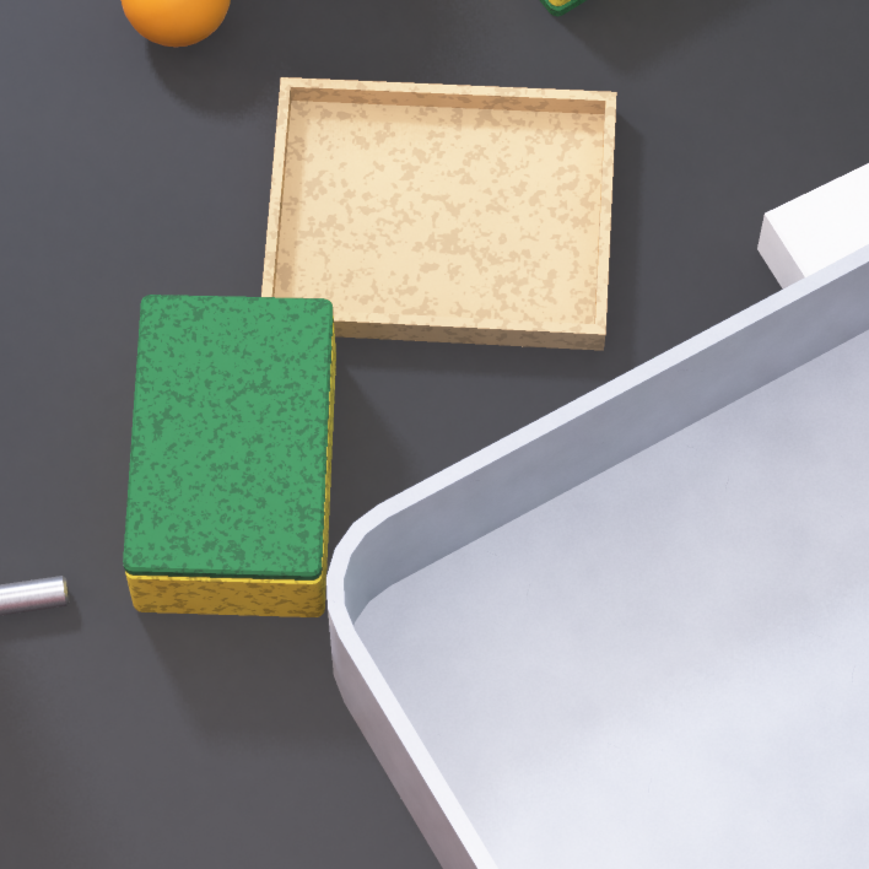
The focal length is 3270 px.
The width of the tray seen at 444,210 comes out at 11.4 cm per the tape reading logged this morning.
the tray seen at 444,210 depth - 110.7 cm
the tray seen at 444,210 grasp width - 11.4 cm
